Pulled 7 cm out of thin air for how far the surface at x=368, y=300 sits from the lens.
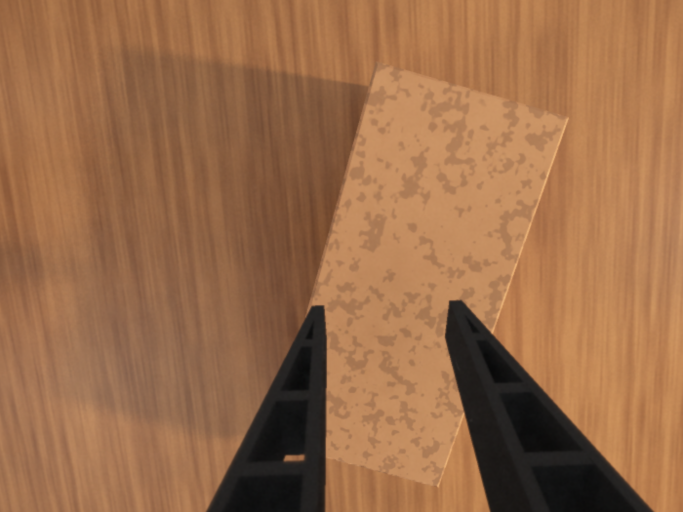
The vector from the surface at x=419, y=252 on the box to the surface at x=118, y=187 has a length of 11 cm.
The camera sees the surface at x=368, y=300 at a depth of 13 cm.
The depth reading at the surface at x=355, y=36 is 15 cm.
